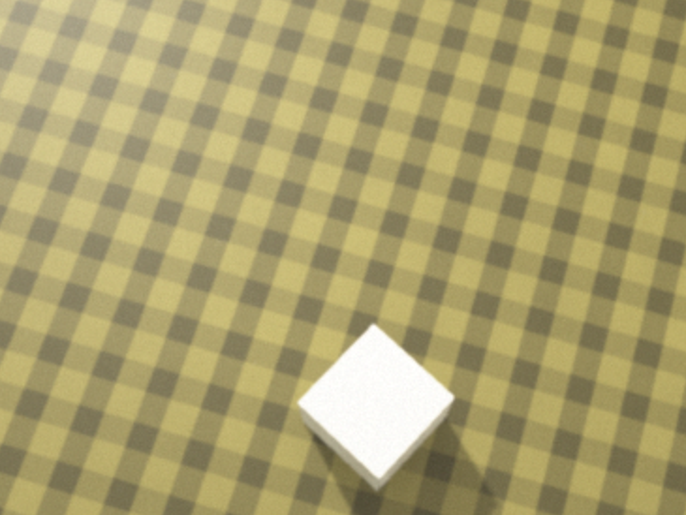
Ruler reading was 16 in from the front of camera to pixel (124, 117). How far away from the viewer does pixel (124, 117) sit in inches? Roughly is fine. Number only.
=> 16
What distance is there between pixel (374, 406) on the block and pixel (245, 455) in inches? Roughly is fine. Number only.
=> 2
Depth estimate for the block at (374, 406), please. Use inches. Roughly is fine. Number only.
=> 13
